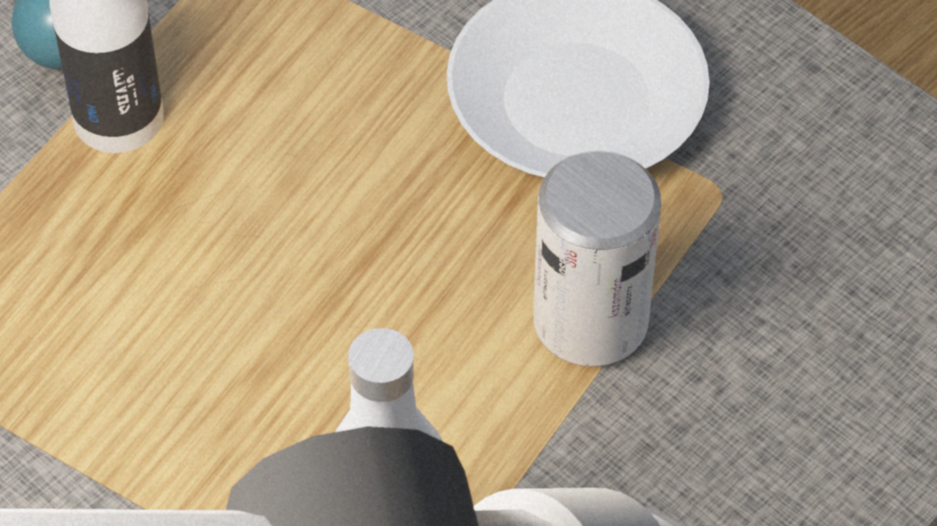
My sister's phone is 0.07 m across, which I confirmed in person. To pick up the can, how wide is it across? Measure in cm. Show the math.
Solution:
Depth ≈ 140.7 cm
Opposite edges: (535, 255), (654, 262)
Span in the image = √((654 - 535)² + (262 - 255)²) = 119 px
Focal length ≈ 2590 px
Actual span = depth × span in the image / focal length = 140.7 × 119 / 2590 = 6.5 cm
